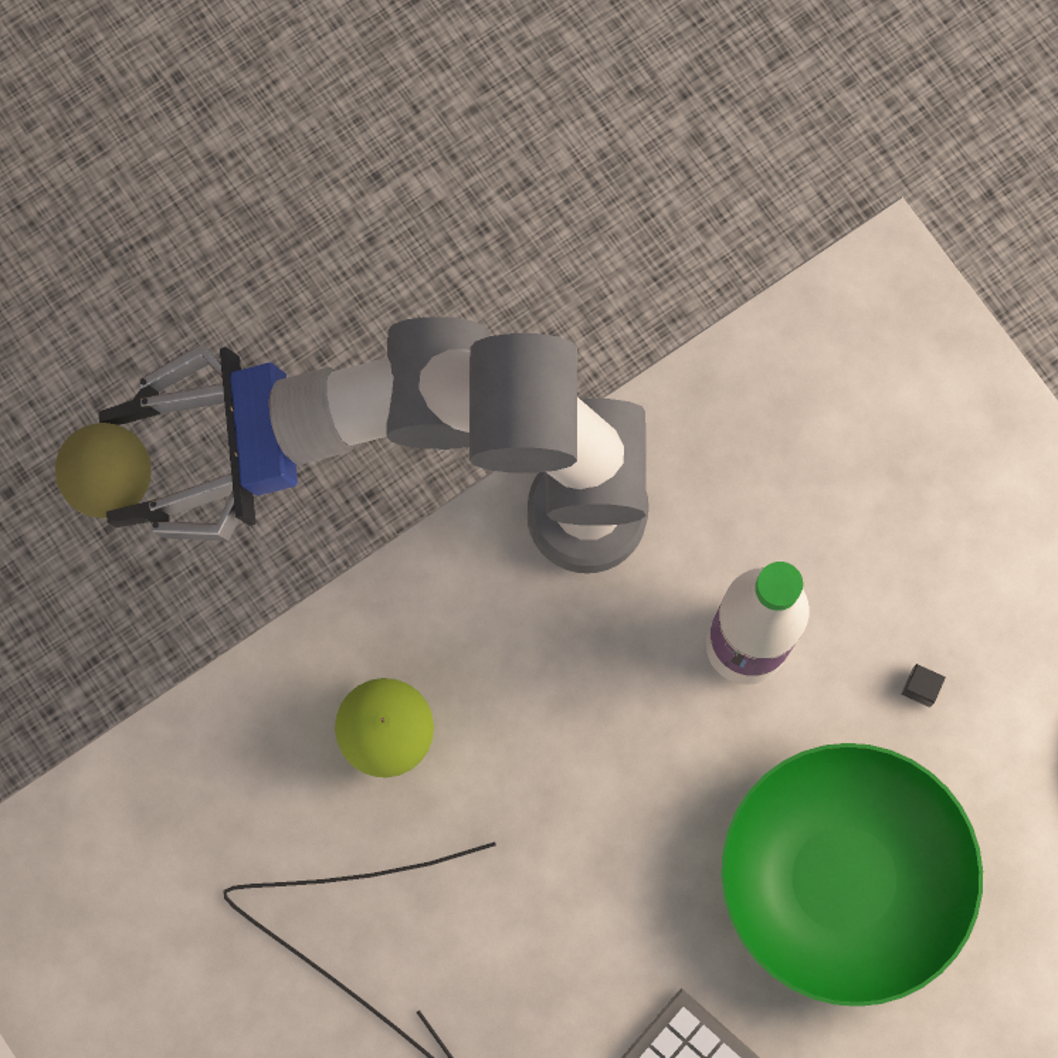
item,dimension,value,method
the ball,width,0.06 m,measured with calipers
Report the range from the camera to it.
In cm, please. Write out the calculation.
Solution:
Physical size ~ 6.0 cm (from the question)
Edges: (58, 487), (145, 449)
Size in pixels = sqrt((145 - 58)**2 + (487 - 449)**2) = 95 px
Focal length ~ 2780 px
Depth = focal length * physical size / size in pixels = 2780 * 6.0 / 95 = 175.6 cm
